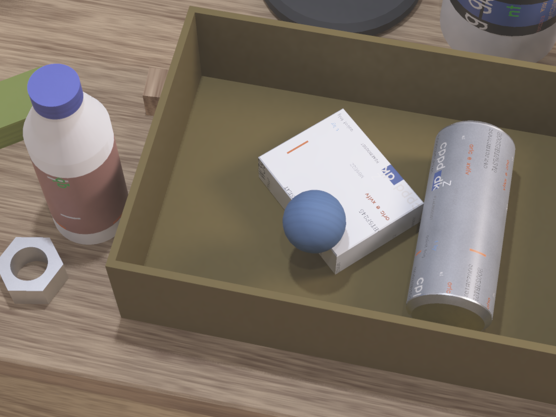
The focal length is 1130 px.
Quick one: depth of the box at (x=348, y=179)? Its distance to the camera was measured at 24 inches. 24 inches
